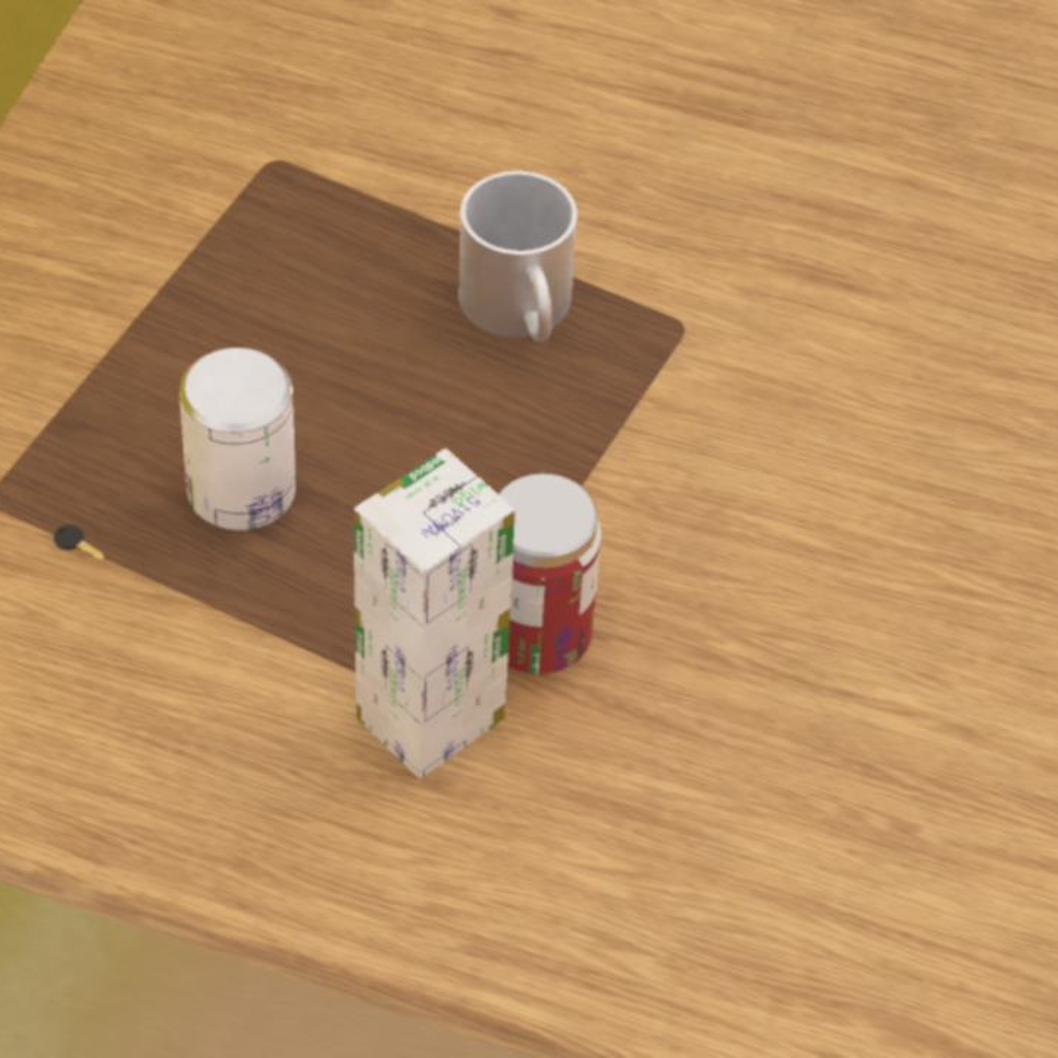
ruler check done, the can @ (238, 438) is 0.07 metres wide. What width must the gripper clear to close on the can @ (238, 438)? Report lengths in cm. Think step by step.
Actual size = 7.0 cm, as given
Answer: 7.0 cm
